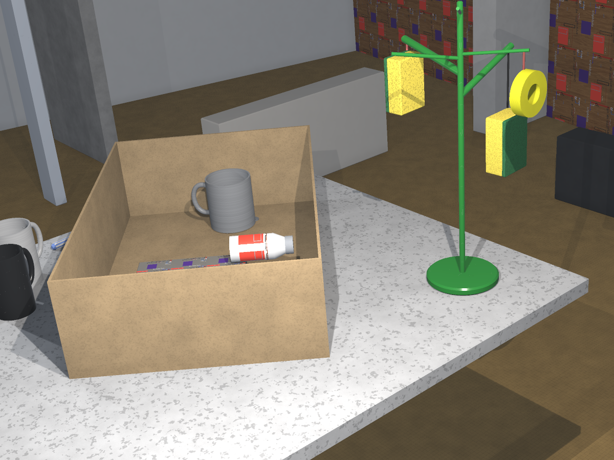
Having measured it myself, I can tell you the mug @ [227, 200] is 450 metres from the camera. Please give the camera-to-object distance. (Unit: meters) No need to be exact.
About 1.8 metres, going by the photo. Is 450 metres a typo?
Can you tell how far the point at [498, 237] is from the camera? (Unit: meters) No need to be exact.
Approximately 3.1 metres
